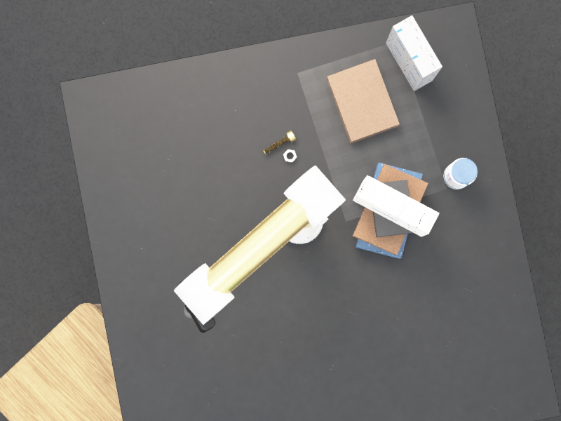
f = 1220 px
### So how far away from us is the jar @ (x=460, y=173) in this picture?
The distance from the camera to the jar @ (x=460, y=173) is 3.18 meters.

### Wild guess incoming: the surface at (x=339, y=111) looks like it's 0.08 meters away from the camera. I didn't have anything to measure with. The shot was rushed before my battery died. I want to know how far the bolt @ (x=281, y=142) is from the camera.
Along the camera's viewing axis, the bolt @ (x=281, y=142) is 3.32 meters out.

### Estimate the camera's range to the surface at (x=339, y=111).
The camera sees the surface at (x=339, y=111) at a depth of 3.32 meters.

